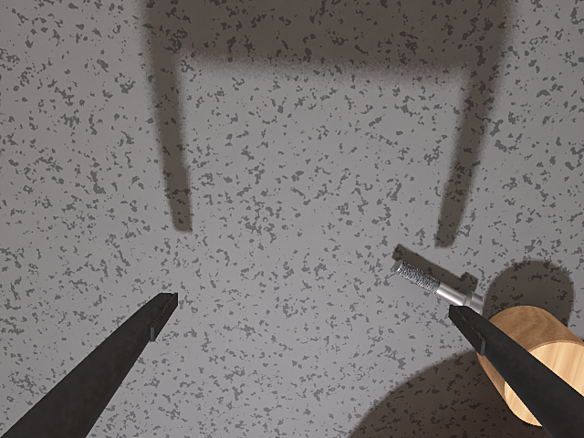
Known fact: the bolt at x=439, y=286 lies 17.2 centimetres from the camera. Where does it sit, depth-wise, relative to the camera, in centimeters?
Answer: 17.2 centimetres.
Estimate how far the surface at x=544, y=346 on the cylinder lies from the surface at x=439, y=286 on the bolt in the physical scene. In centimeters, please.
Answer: 4 centimetres.
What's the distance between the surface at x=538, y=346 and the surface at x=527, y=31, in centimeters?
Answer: 11.1 centimetres.
